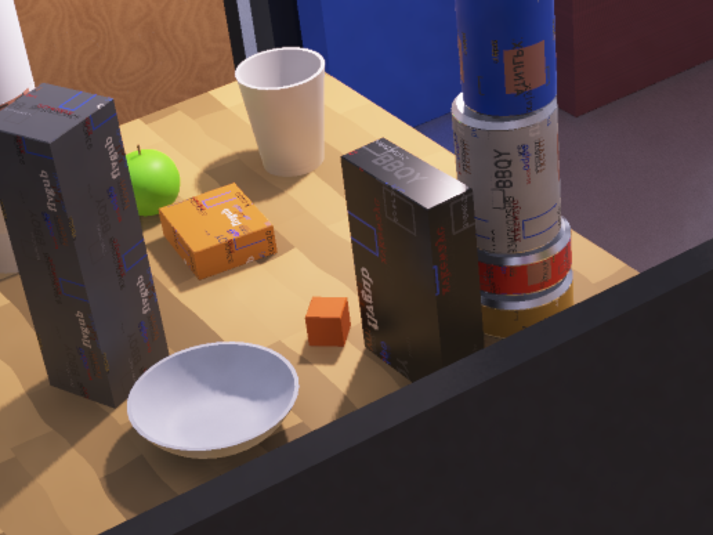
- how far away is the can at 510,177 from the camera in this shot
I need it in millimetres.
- 1118 mm.
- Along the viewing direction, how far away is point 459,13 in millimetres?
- 1076 mm.
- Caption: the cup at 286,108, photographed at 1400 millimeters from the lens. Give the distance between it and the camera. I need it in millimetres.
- 1400 mm.
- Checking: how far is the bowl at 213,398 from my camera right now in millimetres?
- 1180 mm.
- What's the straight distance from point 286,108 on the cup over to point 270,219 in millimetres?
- 99 mm.
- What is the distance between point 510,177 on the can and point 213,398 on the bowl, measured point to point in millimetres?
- 274 mm.
